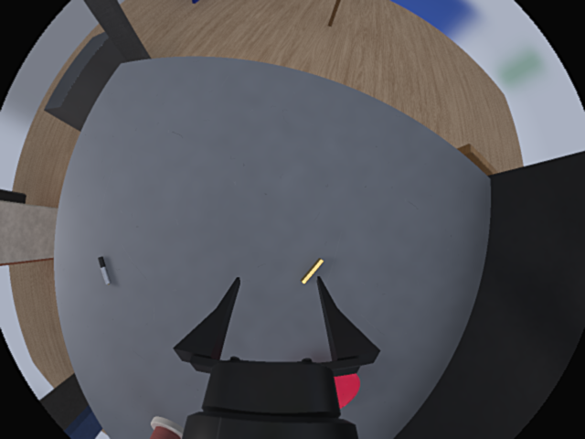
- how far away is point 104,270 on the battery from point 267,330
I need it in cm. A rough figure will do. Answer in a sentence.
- The segment joining point 104,270 on the battery and point 267,330 has a length of 27 cm.
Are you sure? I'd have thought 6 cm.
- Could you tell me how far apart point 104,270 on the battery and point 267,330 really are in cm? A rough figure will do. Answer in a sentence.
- The Euclidean distance from point 104,270 on the battery to point 267,330 measures 27 cm.
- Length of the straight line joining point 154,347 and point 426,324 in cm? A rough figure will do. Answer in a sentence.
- The 3D distance between point 154,347 and point 426,324 comes to 46 cm.
